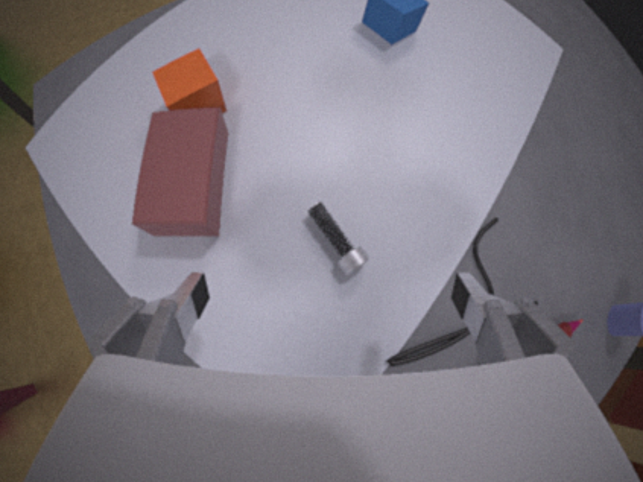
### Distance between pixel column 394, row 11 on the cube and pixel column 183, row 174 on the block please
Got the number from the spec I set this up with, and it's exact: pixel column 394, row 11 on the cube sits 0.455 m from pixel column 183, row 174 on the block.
0.455 m.

